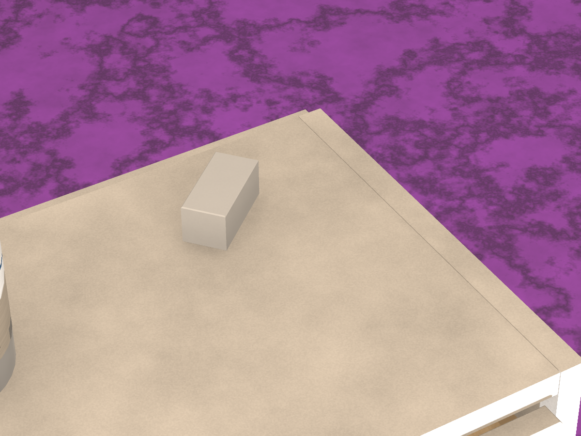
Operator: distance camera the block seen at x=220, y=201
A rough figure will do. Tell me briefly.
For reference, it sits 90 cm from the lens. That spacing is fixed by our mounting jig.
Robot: 90 cm, as you mentioned.
